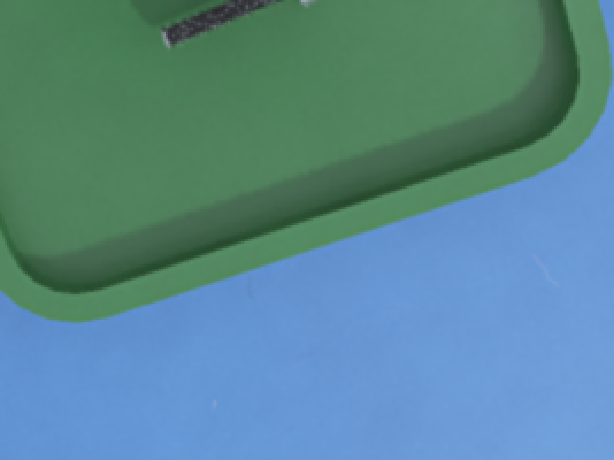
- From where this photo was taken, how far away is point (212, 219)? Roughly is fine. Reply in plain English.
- The z-distance from the camera to point (212, 219) is 0.29 metres.
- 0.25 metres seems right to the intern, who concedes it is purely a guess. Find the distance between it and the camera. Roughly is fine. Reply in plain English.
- Measured from the camera, point (212, 219) is 0.29 metres away.
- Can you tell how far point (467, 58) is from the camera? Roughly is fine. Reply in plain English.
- The camera is separated from point (467, 58) by 0.29 metres.
